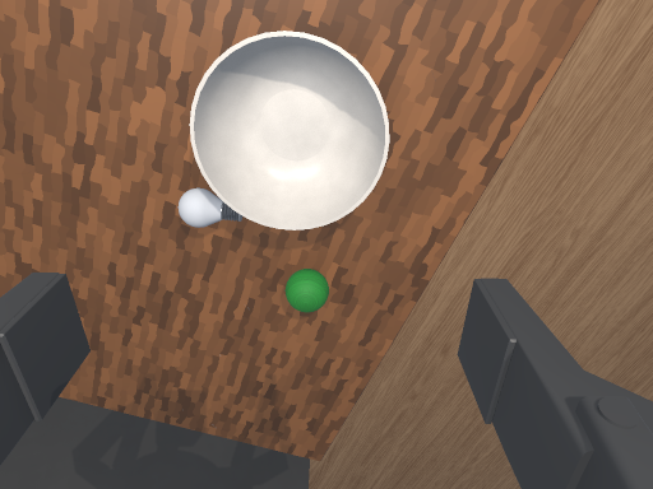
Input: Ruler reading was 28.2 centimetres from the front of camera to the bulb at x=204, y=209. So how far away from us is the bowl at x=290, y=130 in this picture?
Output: Around 27.6 centimetres.
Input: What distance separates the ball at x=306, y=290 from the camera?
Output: Around 30.6 centimetres.
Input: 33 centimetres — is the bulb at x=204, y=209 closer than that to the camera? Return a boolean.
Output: True
